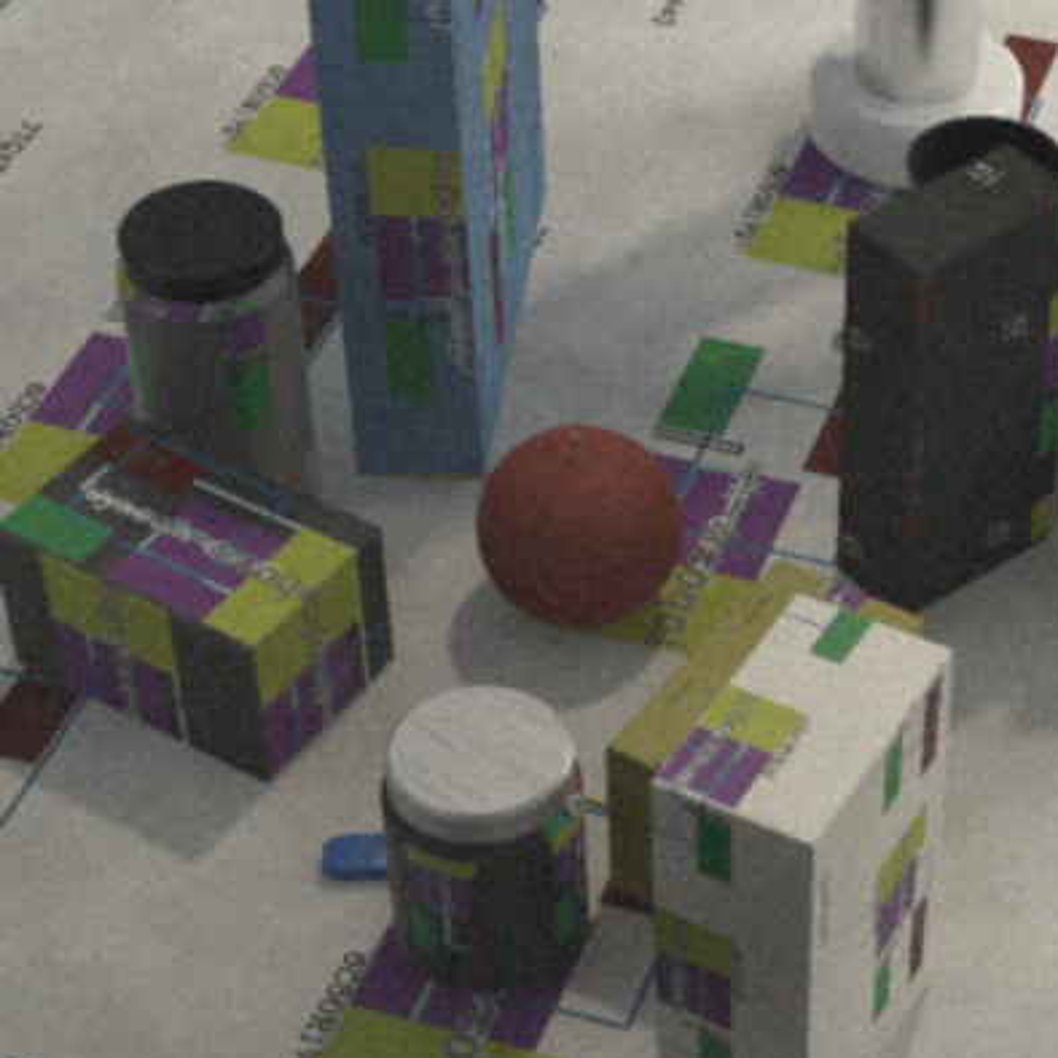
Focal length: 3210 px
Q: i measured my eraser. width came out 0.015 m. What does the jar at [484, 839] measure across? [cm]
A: I'd put it at 6.8 cm.
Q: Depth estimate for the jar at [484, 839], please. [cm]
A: The camera is 110.4 cm from the jar at [484, 839].
